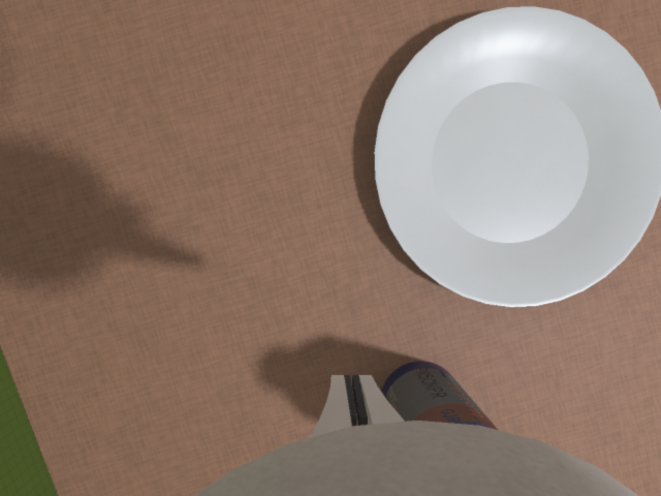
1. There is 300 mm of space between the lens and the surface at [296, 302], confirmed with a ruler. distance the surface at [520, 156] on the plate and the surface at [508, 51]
69 mm
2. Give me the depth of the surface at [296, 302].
300 mm
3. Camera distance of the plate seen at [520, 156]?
294 mm
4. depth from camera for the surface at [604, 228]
290 mm
